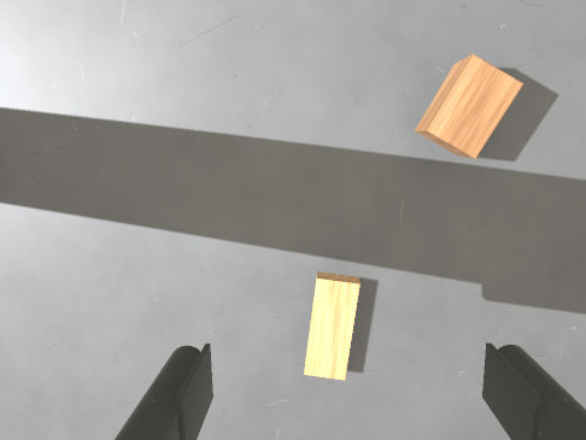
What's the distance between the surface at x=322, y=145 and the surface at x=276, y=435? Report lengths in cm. 23.3cm
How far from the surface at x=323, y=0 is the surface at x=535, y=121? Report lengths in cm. 15.9cm
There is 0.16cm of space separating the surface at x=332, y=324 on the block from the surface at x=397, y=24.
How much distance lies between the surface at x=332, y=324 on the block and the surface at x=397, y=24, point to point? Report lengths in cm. I think there's been a mix-up: it looks like 20.5cm, not 0.16cm.
